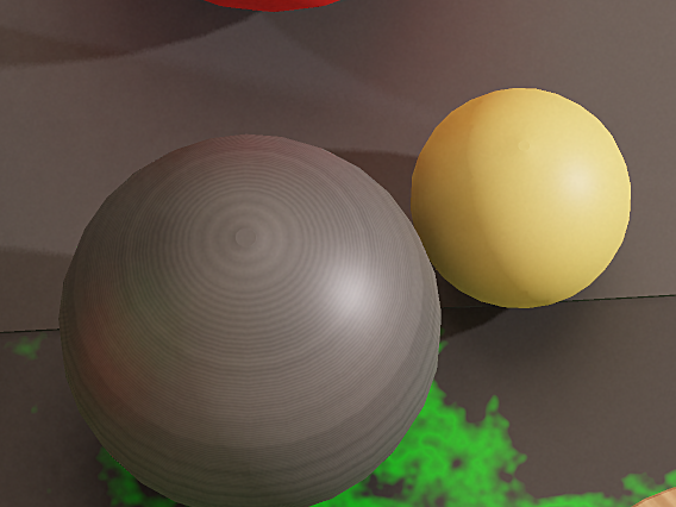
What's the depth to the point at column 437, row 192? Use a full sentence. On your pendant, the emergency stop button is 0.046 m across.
Along the camera's viewing axis, the point at column 437, row 192 is 0.811 m out.
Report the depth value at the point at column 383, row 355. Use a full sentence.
The distance from the camera to the point at column 383, row 355 is 0.773 m.
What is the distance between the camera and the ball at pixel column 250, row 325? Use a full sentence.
The camera is separated from the ball at pixel column 250, row 325 by 0.764 m.
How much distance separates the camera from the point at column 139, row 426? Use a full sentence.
The distance from the camera to the point at column 139, row 426 is 0.775 m.
